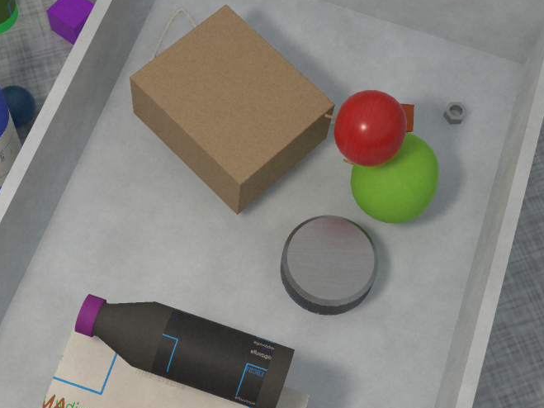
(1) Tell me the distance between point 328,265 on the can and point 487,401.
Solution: approximately 7 inches
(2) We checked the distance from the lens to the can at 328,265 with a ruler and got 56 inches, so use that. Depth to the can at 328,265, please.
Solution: 56 inches
